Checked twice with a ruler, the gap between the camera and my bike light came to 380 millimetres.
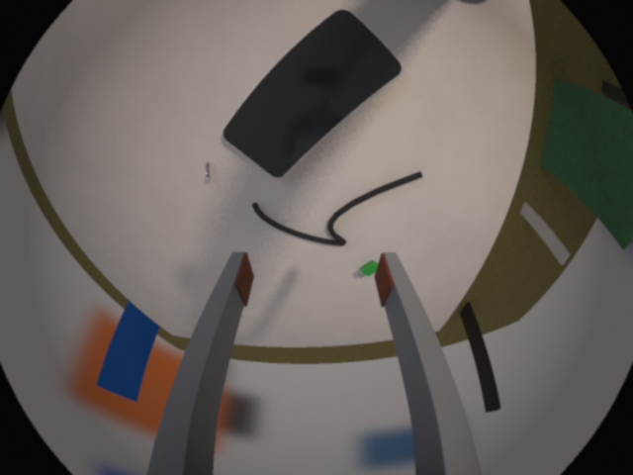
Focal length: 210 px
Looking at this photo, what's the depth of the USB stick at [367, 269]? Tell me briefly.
Somewhere near 272 millimetres.

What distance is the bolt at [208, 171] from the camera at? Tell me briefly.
186 millimetres, roughly.

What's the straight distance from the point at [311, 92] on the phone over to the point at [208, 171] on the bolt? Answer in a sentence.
That's roughly 124 millimetres.

